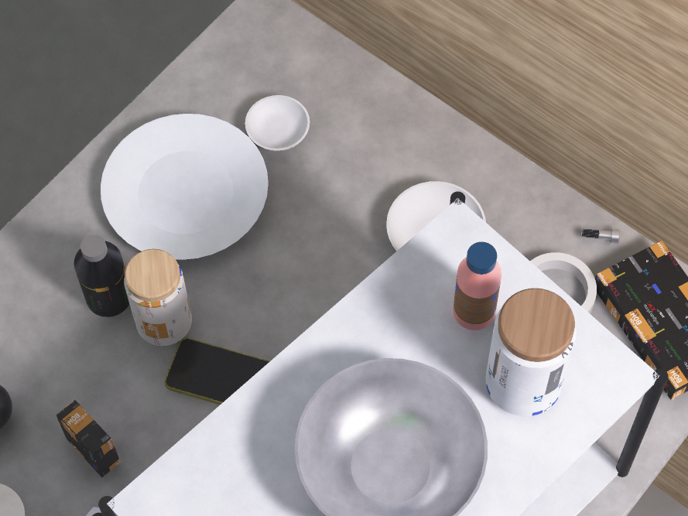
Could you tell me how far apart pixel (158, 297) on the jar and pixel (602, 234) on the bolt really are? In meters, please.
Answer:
0.58 metres
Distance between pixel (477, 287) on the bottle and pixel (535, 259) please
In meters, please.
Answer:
Around 0.43 metres.
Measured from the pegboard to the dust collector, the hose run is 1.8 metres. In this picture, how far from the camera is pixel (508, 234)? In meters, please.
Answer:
About 2.14 metres from the camera.
